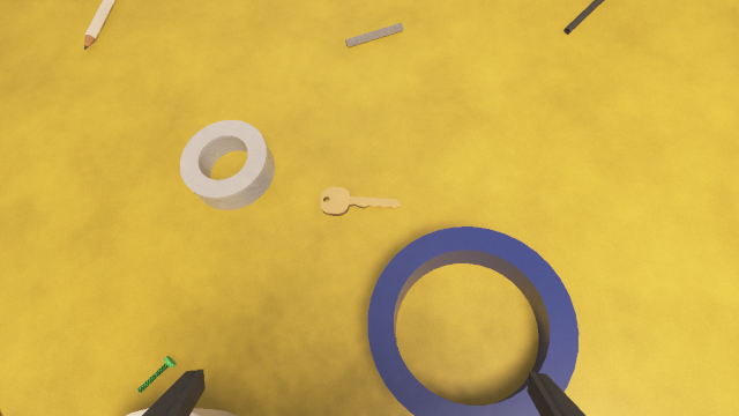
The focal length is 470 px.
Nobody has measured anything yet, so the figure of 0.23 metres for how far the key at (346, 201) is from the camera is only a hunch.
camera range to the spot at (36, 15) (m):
0.394
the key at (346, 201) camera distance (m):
0.29
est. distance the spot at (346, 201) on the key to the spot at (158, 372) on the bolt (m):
0.142
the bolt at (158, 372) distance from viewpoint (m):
0.258
